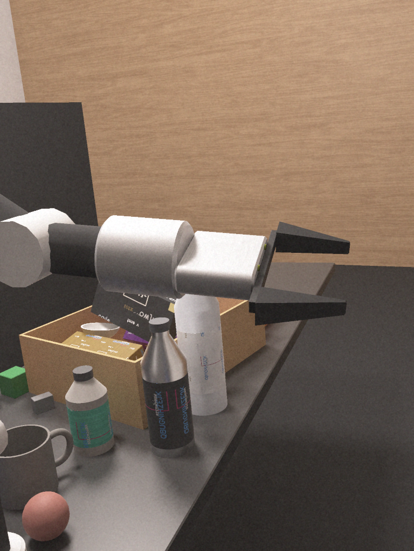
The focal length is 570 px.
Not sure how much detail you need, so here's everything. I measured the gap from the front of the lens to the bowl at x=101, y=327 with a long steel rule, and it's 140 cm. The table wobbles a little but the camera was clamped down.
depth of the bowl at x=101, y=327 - 140 cm
